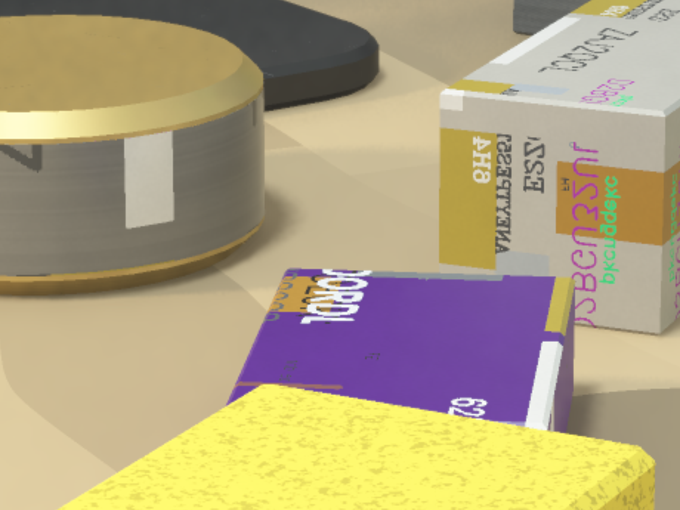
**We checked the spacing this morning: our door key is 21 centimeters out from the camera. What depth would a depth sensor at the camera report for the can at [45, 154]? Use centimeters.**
That's 65.7 centimeters.

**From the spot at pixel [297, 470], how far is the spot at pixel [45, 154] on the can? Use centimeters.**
Close to 17.7 centimeters.

